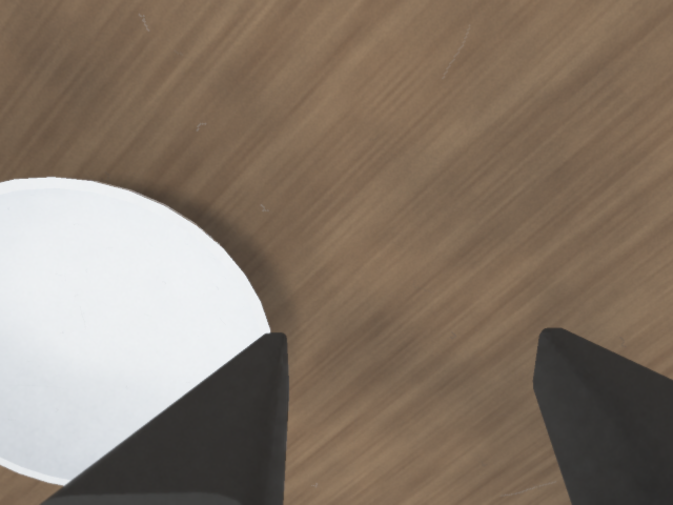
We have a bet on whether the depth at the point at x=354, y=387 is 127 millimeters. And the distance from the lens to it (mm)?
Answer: Roughly 249 millimeters
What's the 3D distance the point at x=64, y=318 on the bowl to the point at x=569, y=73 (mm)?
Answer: Roughly 174 millimeters
